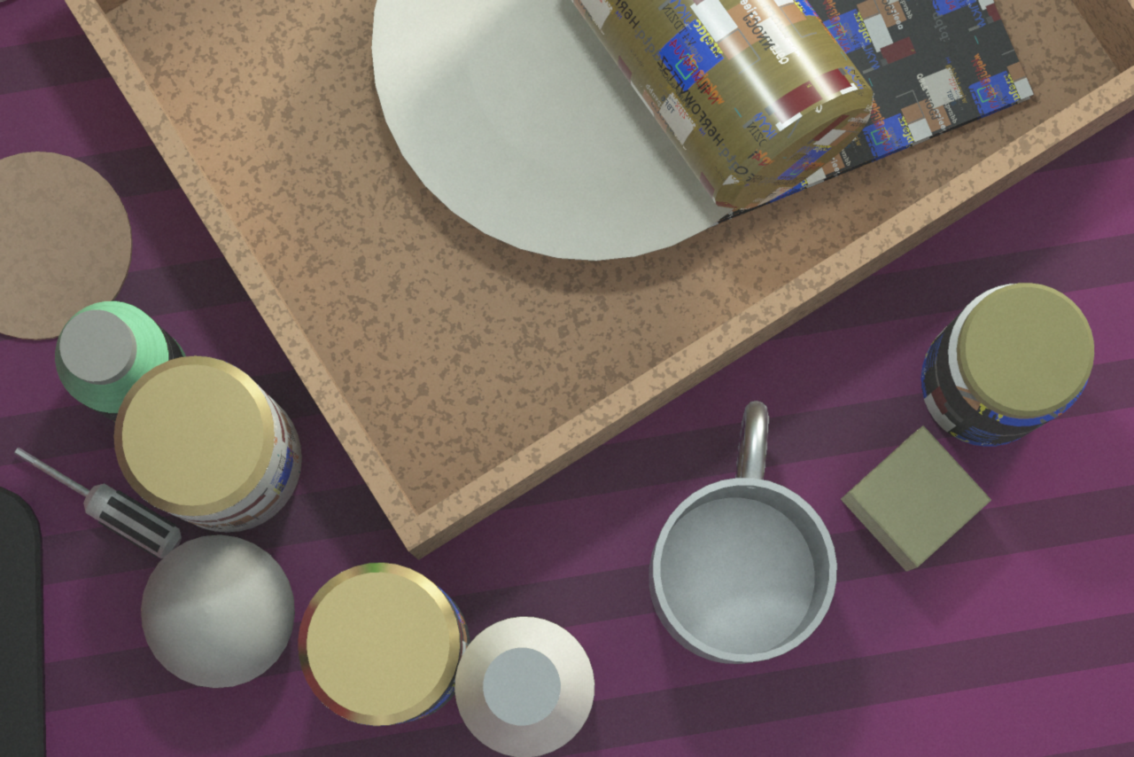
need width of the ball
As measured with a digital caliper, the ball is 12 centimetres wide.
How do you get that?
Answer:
Actual span = 12.0 cm (as stated)
So the width is 12.0 cm.
